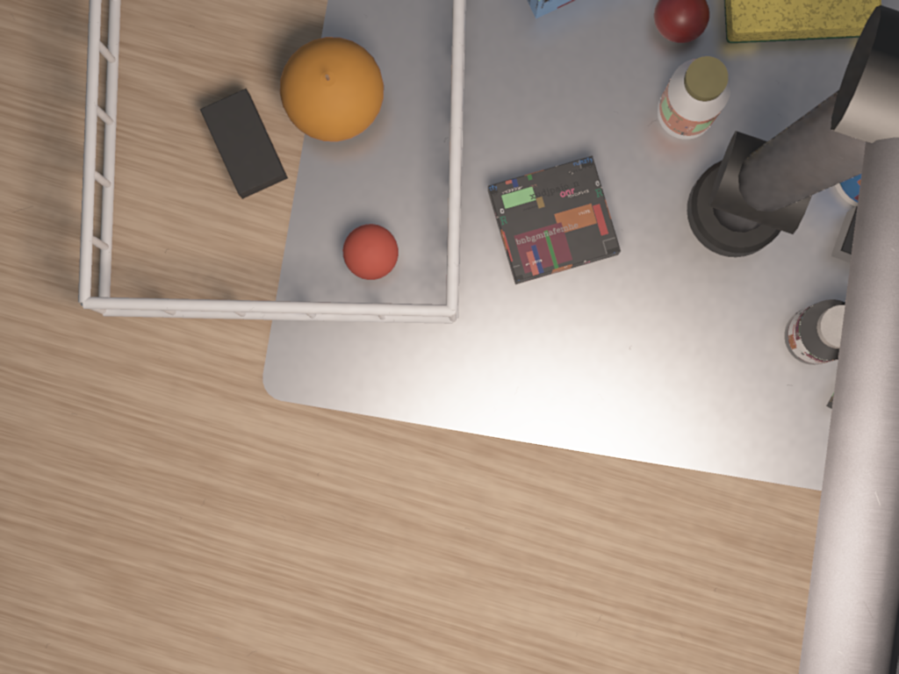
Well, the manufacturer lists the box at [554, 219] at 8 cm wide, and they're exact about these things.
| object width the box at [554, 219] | 8 cm |
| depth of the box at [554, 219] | 126 cm |
